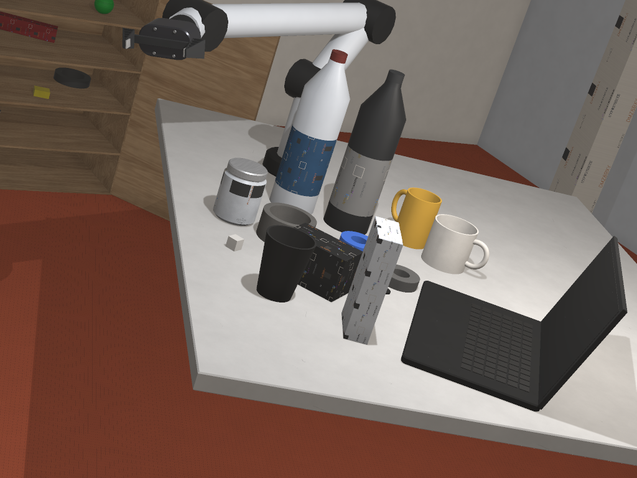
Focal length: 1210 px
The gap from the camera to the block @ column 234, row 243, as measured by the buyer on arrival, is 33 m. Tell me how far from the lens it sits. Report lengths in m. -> That 33 m doesn't fit this picture. I'd estimate 2.04 m.
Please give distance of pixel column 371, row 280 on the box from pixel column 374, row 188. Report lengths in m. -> 0.44 m.
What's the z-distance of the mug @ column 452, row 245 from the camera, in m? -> 2.22 m.
